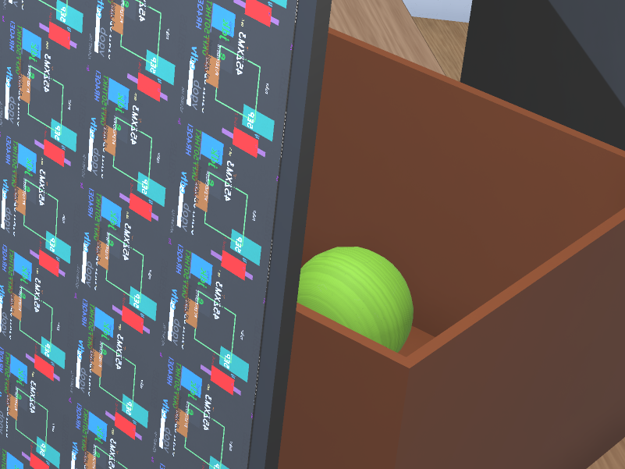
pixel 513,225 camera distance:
128 centimetres
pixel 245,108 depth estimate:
82.9 centimetres
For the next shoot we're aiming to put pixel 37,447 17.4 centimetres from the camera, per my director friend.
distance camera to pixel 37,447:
100.5 centimetres
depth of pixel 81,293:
94.2 centimetres
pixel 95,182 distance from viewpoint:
91.1 centimetres
